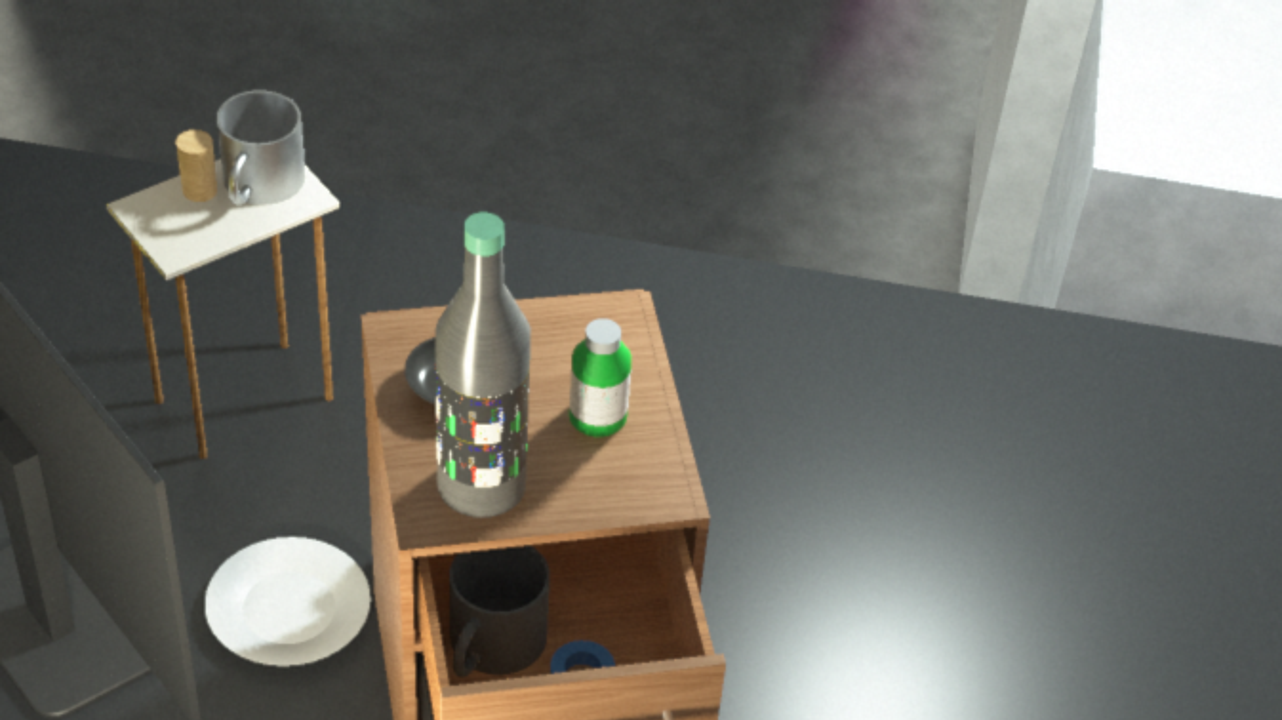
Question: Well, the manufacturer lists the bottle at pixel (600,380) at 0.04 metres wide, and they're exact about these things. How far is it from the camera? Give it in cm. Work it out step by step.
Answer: Actual span = 4.0 cm, as given
Edge pixels: (572, 375), (629, 379)
Span in pixels = √((629 − 572)² + (379 − 375)²) = 57 px
Focal length ≈ 2330 px
Depth = focal length × actual span ÷ span in pixels = 2330 × 4.0 ÷ 57 = 163.5 cm
